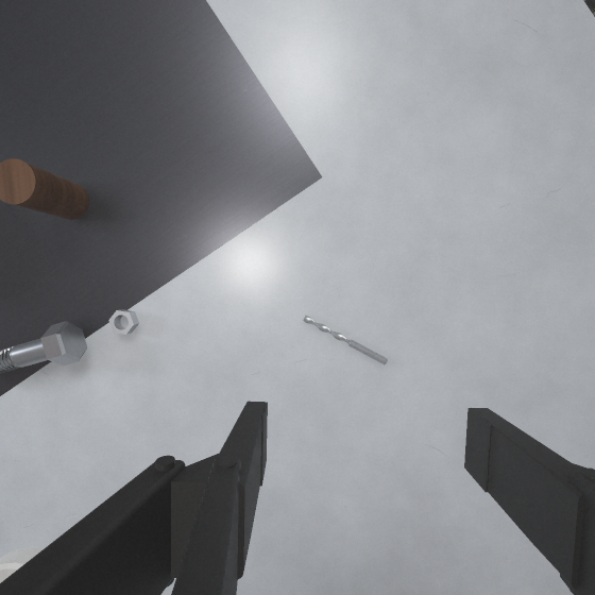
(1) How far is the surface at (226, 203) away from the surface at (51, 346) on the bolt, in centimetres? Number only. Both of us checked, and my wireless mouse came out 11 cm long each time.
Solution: 18.4
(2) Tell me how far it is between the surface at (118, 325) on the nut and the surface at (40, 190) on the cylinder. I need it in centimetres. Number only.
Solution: 11.8
